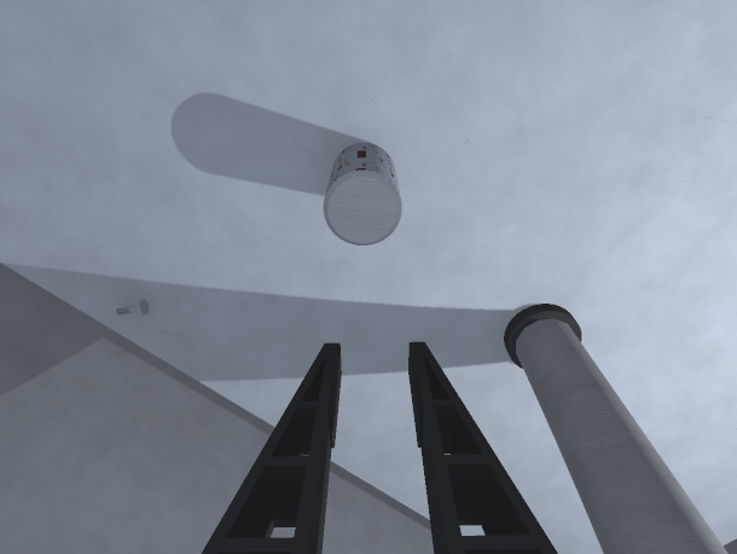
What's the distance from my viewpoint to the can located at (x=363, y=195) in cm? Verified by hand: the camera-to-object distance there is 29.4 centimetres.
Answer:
The camera is 29.4cm from the can located at (x=363, y=195).
